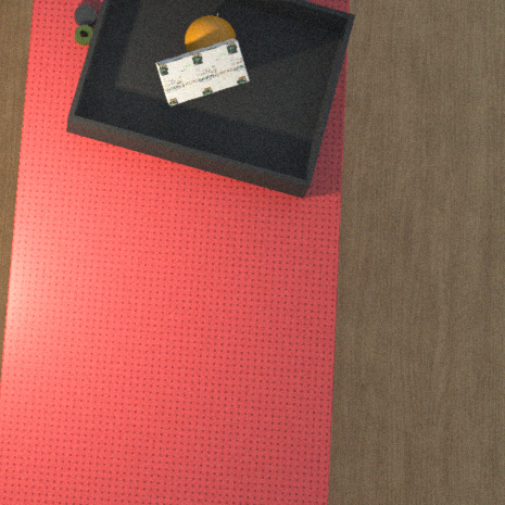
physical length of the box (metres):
0.13
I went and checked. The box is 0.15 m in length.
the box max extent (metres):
0.15
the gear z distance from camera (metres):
3.17
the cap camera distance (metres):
3.18
